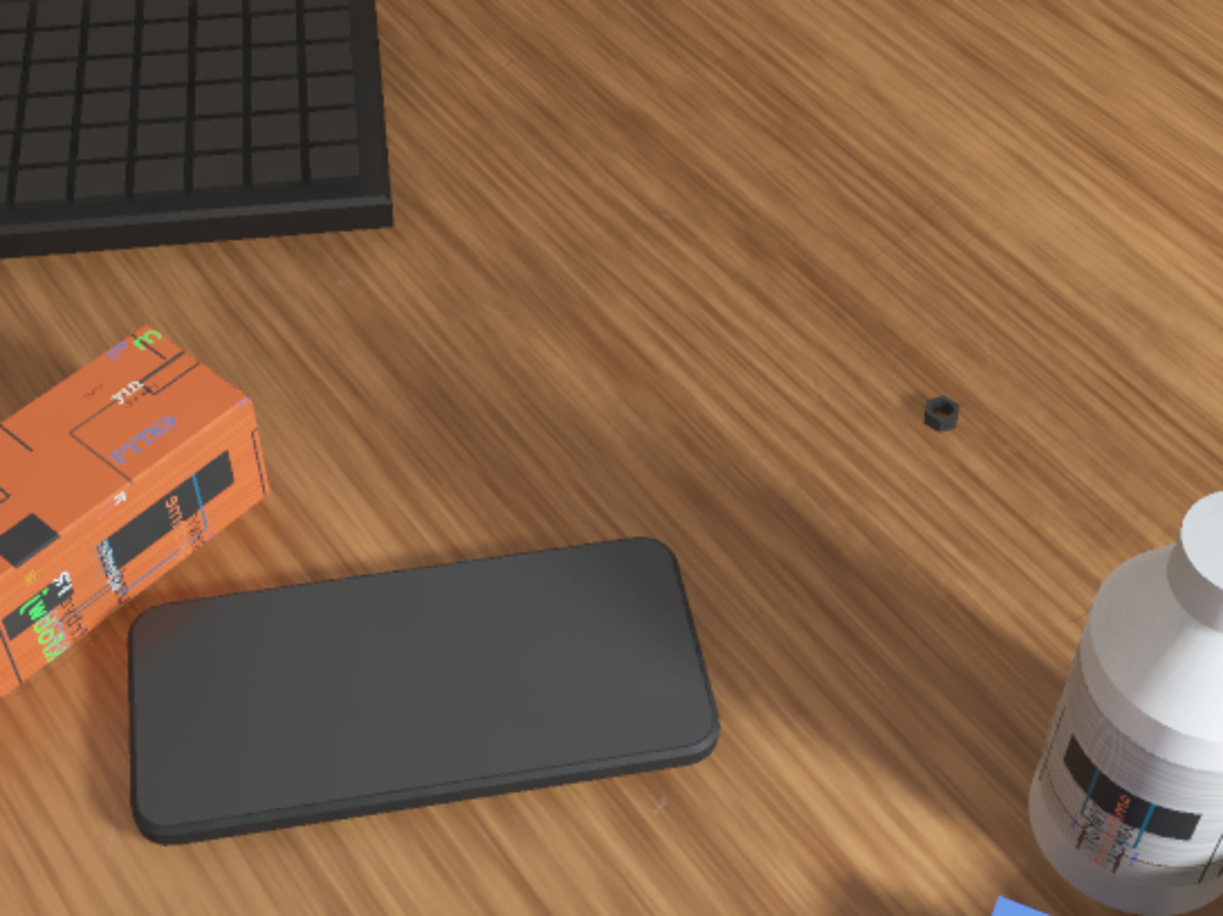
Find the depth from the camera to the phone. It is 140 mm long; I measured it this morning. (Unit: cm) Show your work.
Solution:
Real size = 14.0 cm (your figure)
Edge pixels: (130, 730), (698, 643)
Size in pixels = √((698 - 130)² + (730 - 643)²) = 575 px
Focal length ≈ 1860 px
Distance = focal length · real size / size in pixels = 1860 · 14.0 / 575 = 45.3 cm
